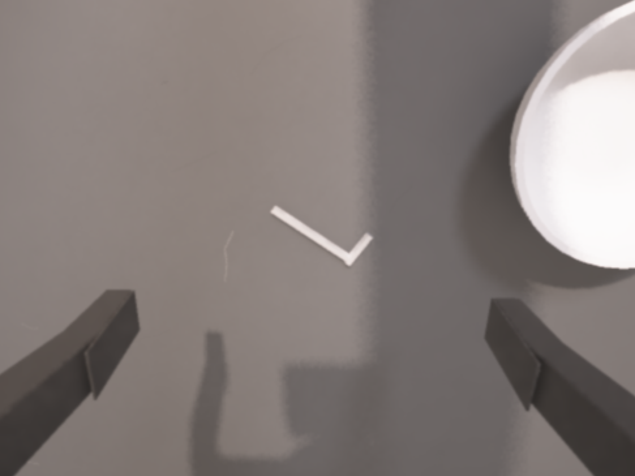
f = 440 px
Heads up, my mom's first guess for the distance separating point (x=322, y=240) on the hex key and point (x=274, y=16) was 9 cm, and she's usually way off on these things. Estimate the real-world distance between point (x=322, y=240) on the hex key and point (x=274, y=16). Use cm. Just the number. 9.7
